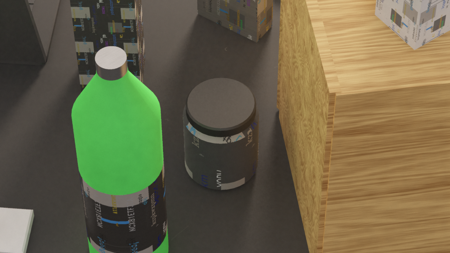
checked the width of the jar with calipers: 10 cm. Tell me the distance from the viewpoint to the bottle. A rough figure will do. Depth: 163 cm.
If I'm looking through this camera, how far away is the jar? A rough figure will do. That's 183 cm.
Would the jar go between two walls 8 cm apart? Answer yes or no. No
